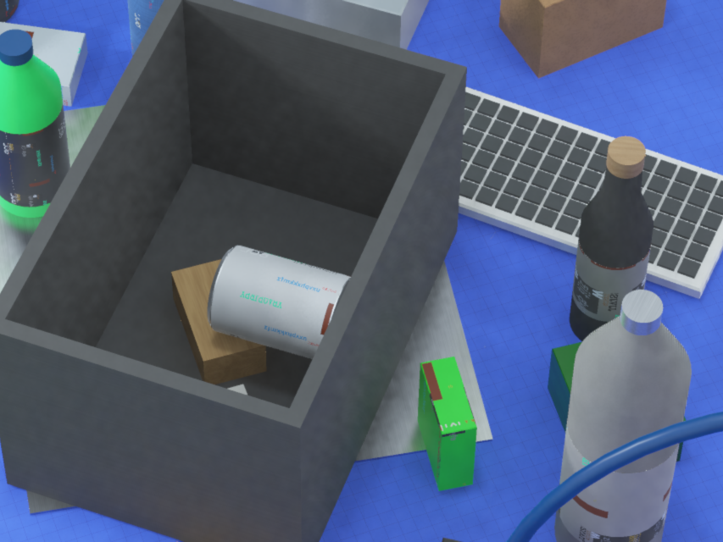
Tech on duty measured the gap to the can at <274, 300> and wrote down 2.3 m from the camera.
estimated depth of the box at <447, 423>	2.26 m
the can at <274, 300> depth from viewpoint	2.3 m
